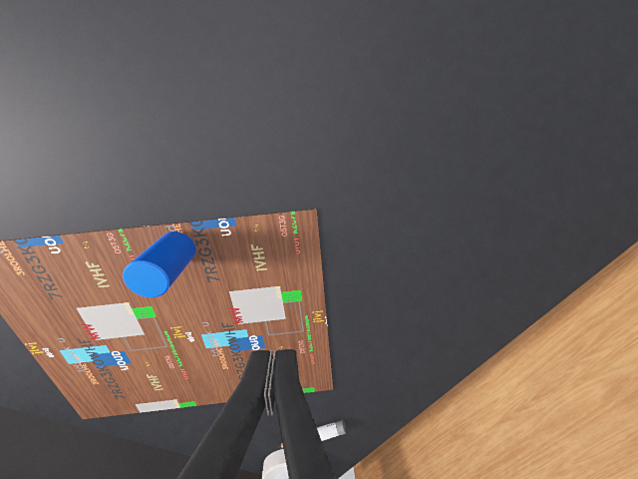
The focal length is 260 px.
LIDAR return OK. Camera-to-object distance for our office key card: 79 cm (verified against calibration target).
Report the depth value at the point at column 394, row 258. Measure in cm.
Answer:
about 27.6 cm
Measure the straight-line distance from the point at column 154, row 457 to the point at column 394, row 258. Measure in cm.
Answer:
about 62.4 cm
